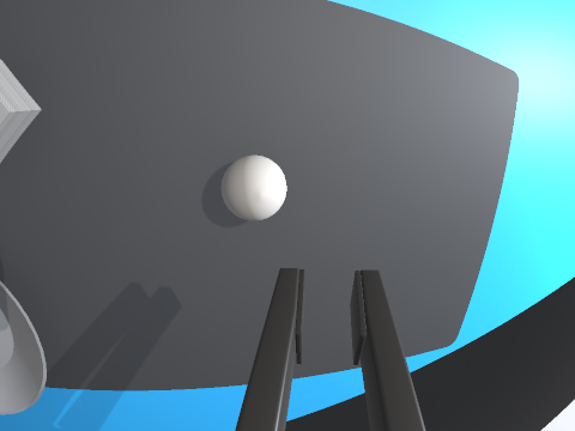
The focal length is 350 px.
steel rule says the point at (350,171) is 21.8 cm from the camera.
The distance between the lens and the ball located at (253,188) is 16.7 cm.
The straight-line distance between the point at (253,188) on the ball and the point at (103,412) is 21.4 cm.
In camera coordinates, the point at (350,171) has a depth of 21.8 cm.
